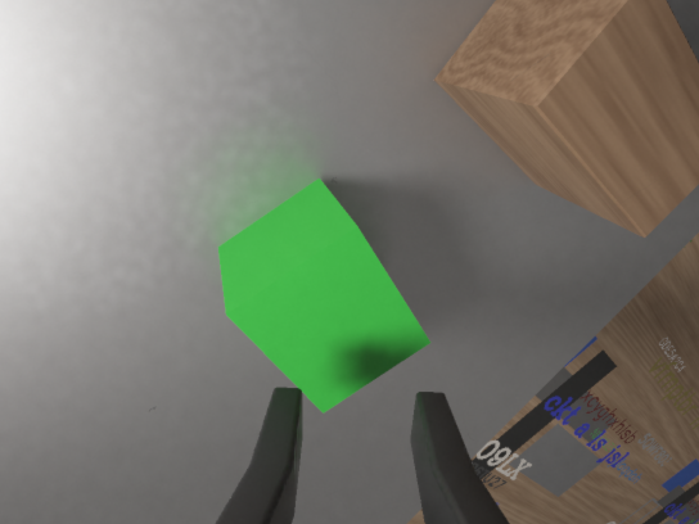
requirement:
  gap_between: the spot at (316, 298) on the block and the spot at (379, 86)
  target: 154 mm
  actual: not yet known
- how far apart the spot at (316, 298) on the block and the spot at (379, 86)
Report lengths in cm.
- Approximately 7.7 cm
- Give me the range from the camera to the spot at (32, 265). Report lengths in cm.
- Approximately 14.7 cm
